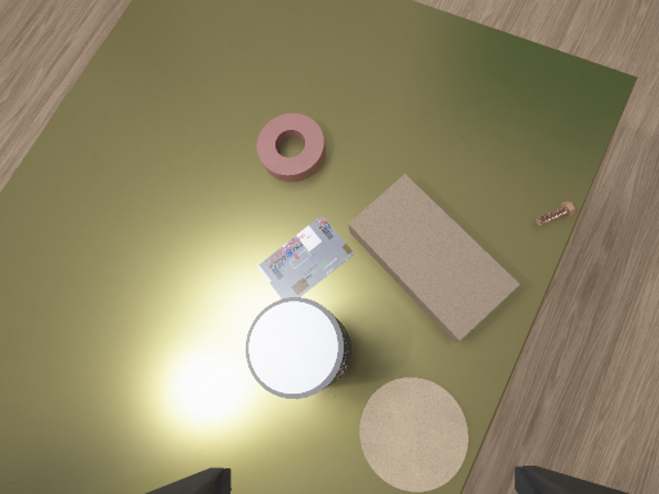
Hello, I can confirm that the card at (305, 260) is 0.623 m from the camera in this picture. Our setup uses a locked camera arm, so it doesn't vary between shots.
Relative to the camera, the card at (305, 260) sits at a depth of 0.623 m.
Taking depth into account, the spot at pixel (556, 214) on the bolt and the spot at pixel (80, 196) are 0.693 m apart.
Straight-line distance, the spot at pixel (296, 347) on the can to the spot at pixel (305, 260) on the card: 0.194 m.
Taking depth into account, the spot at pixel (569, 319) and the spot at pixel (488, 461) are 0.583 m apart.
